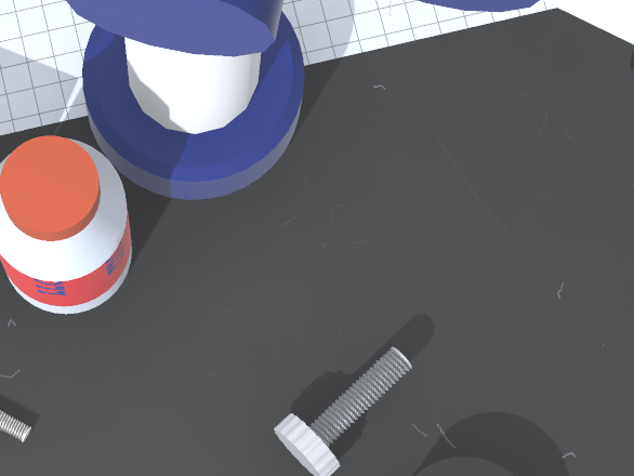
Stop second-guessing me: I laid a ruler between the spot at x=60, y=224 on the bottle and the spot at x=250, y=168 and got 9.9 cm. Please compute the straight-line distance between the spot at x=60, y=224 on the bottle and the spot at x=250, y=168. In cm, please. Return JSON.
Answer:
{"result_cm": 9.9}
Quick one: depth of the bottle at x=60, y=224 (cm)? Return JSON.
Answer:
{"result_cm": 67.2}
